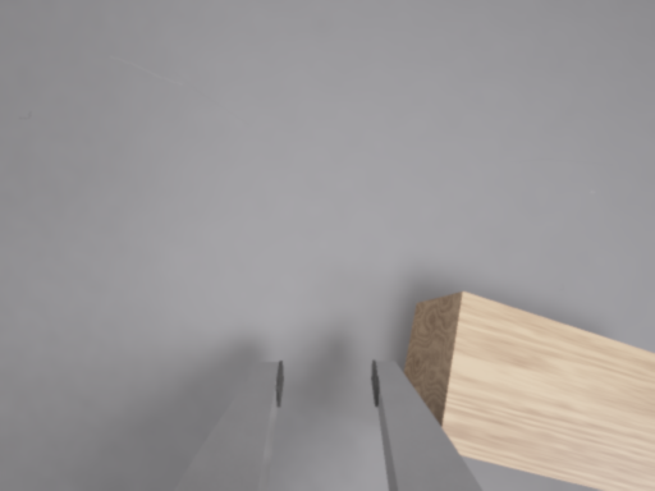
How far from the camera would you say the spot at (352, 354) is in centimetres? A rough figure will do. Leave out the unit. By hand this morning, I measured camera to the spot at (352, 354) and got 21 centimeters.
21
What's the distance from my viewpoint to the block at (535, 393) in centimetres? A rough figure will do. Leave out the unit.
18
